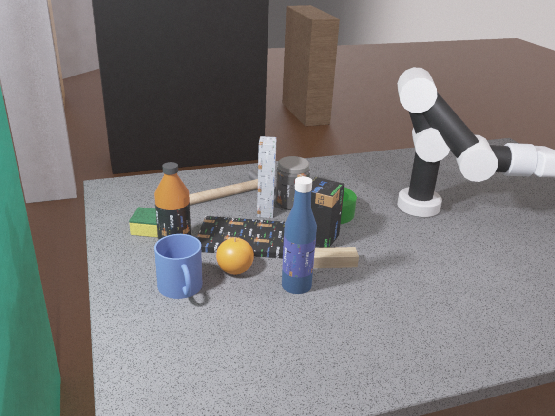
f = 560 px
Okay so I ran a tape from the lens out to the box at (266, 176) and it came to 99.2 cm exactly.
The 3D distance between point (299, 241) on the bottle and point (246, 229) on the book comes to 20 cm.
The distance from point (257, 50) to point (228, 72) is 14.6 cm.
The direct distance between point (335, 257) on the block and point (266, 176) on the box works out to 20.3 cm.
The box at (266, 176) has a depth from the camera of 99.2 cm.
